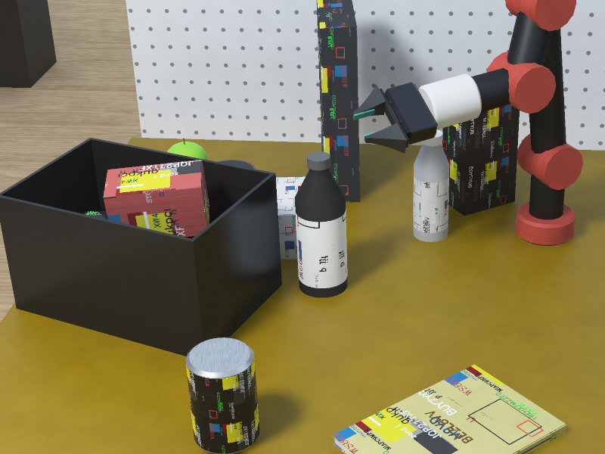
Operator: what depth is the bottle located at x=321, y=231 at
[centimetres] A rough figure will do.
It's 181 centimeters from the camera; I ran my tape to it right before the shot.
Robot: 181
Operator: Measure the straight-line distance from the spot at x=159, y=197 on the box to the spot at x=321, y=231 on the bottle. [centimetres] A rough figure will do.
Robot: 26
